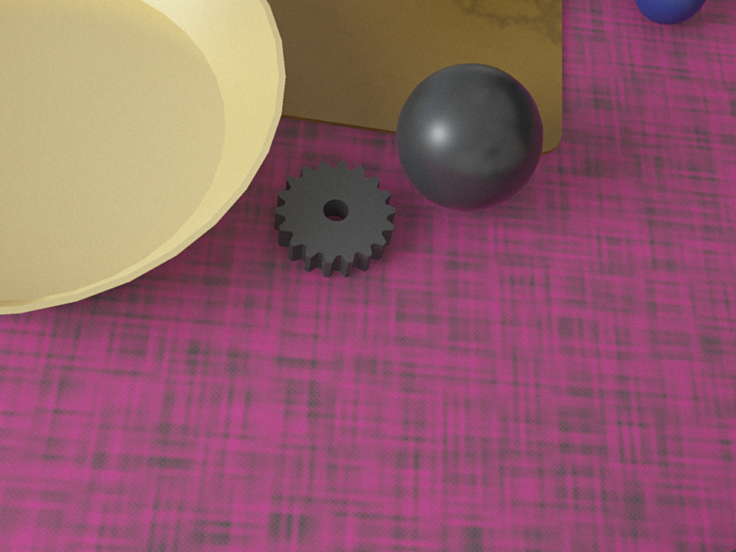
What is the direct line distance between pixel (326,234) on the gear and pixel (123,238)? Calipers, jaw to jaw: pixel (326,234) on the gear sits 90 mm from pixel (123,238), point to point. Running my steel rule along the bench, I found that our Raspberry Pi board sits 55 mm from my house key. 90 mm.
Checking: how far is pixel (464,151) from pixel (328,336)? 100 mm.
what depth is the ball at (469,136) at 406 mm.
